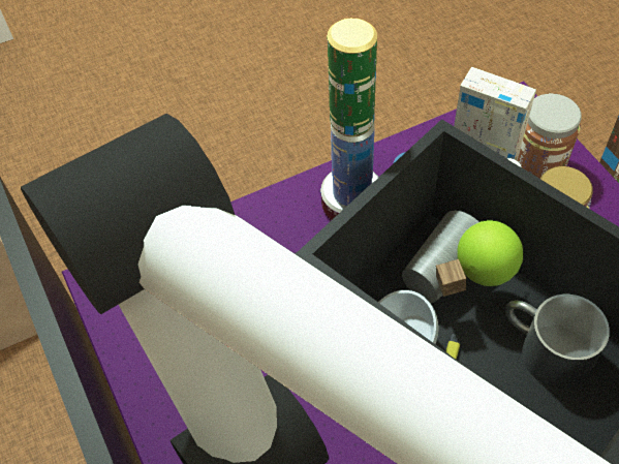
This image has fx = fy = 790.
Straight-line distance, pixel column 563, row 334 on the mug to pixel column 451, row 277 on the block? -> Approximately 174 mm.
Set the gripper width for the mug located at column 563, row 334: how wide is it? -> Approximately 98 mm.
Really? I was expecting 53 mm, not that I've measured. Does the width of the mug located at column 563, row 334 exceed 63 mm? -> Yes.
